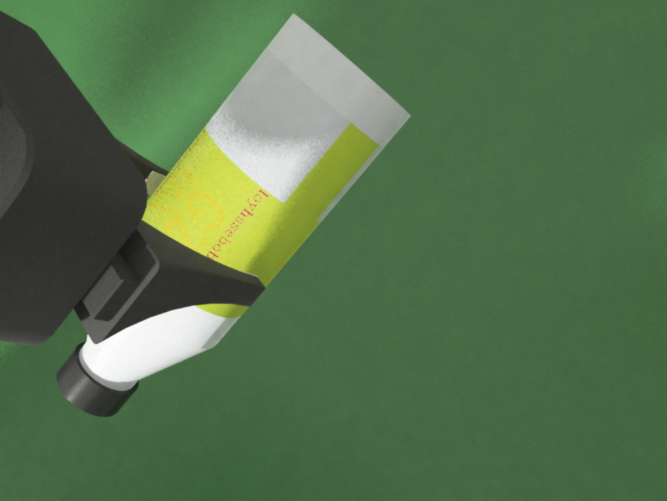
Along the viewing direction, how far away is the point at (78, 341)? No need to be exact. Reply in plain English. 140 cm or so.
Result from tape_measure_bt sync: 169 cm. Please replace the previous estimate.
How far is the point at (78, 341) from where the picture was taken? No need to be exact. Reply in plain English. That's given as 169 cm.
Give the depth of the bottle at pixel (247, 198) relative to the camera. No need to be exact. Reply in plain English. That's 28 cm.
